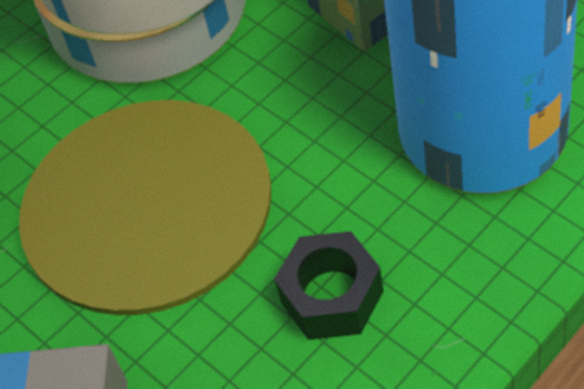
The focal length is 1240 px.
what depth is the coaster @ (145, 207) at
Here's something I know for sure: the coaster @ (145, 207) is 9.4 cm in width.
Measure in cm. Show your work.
Real size = 9.4 cm (given)
Edge pixels: (23, 248), (267, 167)
Size in the image = sqrt((267 - 23)^2 + (248 - 167)^2) = 257 px
Depth = focal length * real size / size in the image = 1240 * 9.4 / 257 = 45.4 cm
